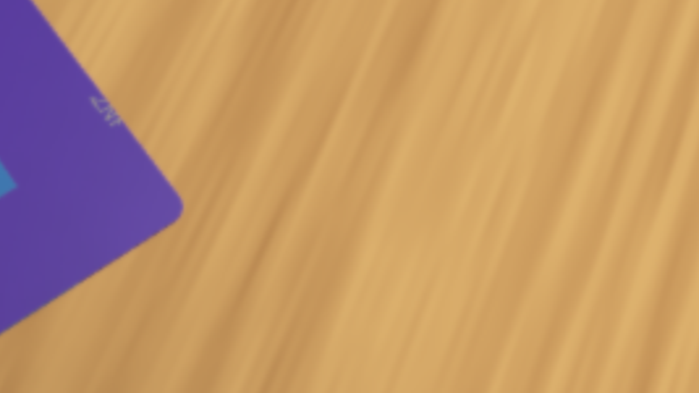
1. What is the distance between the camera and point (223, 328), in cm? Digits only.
23.6
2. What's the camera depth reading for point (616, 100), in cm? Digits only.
26.1
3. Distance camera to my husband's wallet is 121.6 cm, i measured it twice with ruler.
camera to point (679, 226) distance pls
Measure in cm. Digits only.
25.2
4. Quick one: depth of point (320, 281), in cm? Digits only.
24.1
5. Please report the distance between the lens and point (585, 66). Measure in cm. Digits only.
26.3
